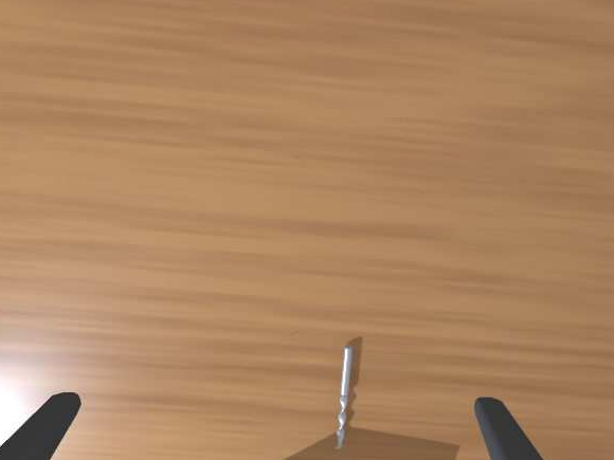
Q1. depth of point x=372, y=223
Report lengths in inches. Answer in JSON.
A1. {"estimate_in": 7.6}

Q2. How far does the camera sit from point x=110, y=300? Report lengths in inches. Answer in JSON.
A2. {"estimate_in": 8.1}

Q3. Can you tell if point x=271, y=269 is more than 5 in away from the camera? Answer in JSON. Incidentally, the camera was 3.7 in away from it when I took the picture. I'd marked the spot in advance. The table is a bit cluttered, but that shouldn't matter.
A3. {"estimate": false}

